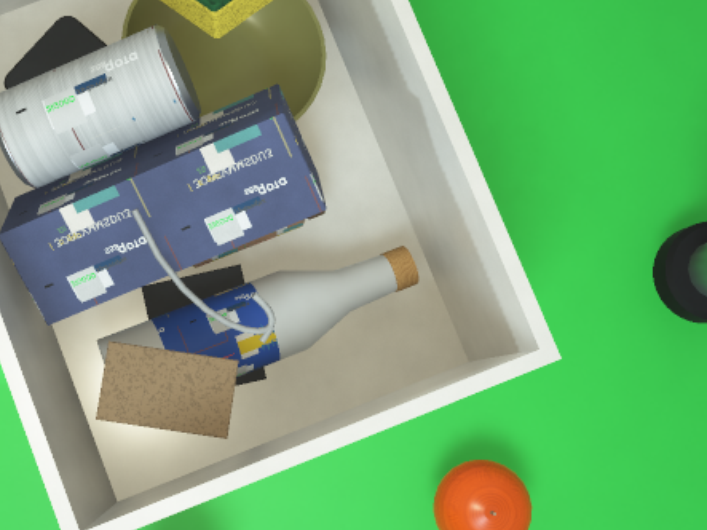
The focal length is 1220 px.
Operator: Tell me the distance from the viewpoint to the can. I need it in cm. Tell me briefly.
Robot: The depth is 75.7 cm.
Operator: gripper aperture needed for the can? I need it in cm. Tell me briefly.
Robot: roughly 6.4 cm
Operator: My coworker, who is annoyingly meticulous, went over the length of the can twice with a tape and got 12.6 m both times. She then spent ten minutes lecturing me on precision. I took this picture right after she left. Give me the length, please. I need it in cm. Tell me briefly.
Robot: It looks closer to 12.6 cm, so I'd double-check that 12.6 m.
